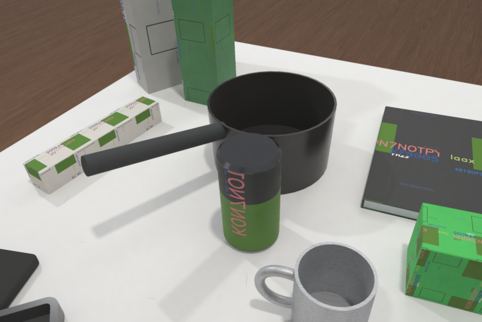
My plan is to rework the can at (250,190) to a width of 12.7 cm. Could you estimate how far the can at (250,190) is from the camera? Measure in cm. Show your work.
Physical span ~ 6.3 cm
Endpoints: (219, 192), (280, 192)
Apparent span = 280 - 219 = 61 px
Focal length ~ 400 px
Distance from the camera = focal length * physical span / apparent span = 400 * 6.3 / 61 = 41.3 cm
